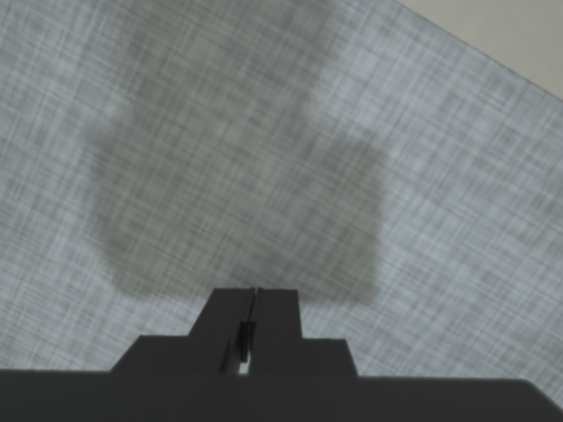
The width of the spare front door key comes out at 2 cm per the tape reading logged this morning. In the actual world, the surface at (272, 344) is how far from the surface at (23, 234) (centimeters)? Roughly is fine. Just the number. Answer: 12
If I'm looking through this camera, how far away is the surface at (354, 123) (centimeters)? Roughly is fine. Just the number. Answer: 12
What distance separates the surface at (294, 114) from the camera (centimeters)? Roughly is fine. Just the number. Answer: 12
